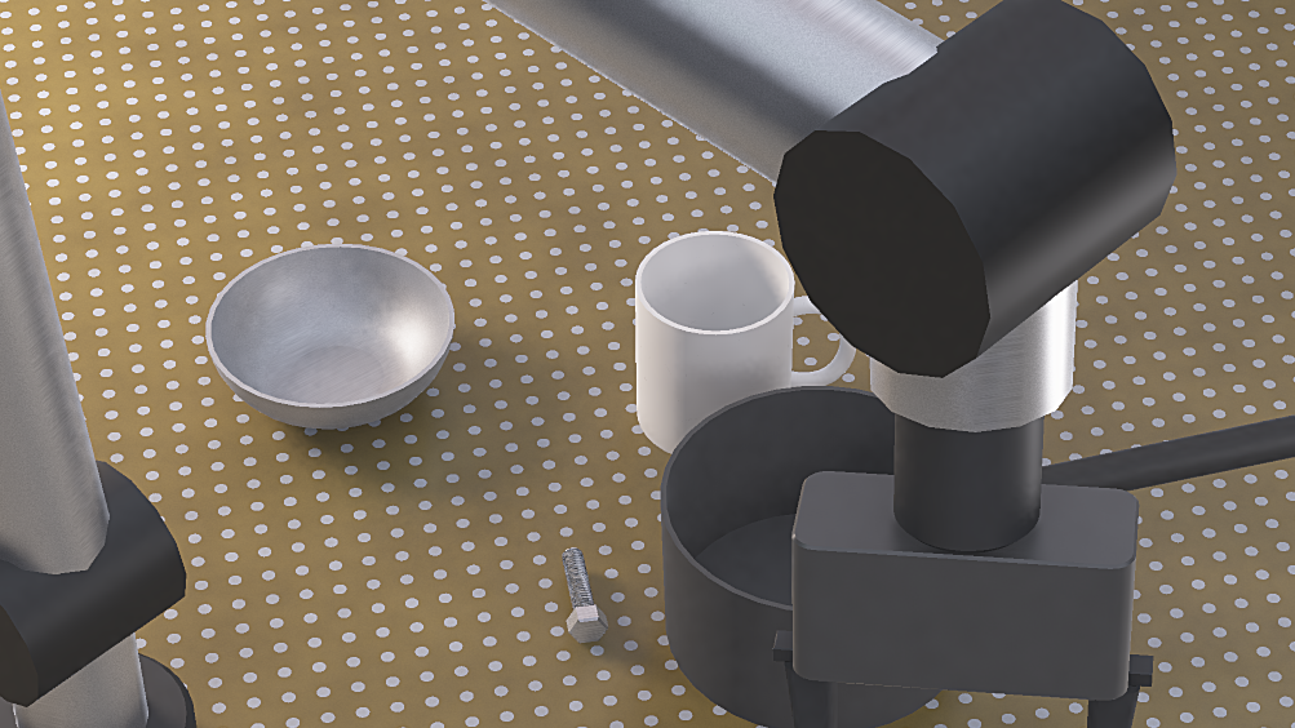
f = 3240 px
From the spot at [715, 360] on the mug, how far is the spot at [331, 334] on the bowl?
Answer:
About 0.26 m.
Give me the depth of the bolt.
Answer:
About 1.74 m.
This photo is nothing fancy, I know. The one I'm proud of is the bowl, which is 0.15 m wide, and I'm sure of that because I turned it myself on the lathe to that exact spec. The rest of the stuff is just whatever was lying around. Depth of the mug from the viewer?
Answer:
About 1.89 m.
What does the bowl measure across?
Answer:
0.15 m.
